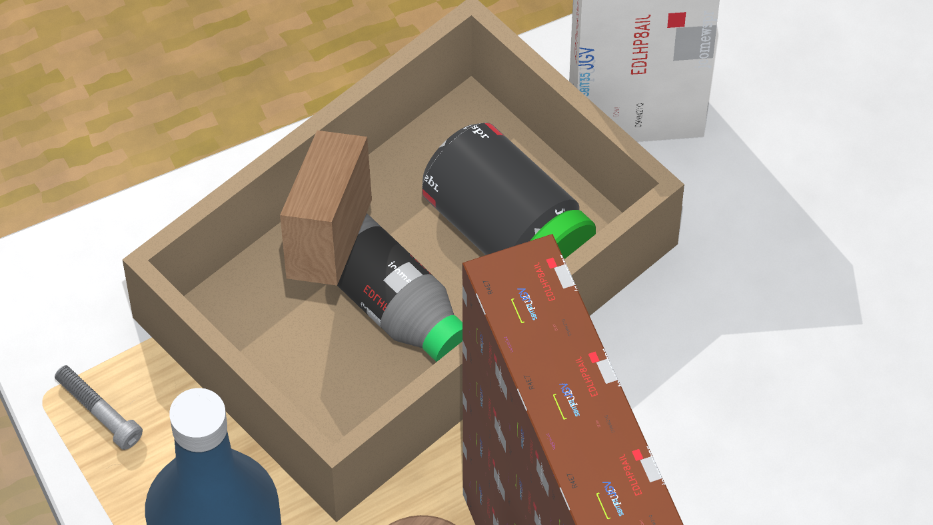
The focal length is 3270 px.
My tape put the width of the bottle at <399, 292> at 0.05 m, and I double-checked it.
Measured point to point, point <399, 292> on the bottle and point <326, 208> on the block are 0.09 m apart.
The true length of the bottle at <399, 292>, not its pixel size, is 0.1 m.
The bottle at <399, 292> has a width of 0.05 m.
